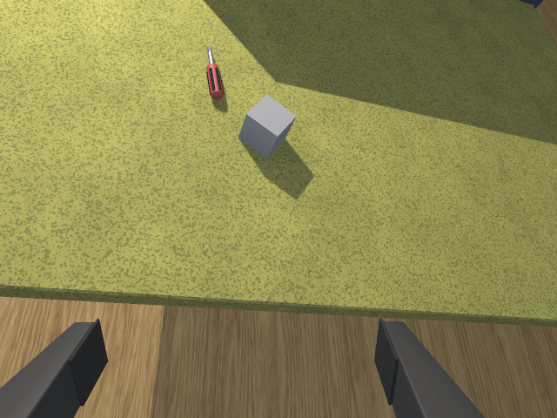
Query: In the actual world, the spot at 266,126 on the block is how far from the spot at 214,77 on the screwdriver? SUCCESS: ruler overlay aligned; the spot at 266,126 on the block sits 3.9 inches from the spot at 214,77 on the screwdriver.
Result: It comes to 3.9 inches.
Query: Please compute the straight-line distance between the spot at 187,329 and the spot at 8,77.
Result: I get 34.8 inches.
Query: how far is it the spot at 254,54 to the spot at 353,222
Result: I get 10 inches.
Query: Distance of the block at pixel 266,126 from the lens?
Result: Depth: 15.2 inches.
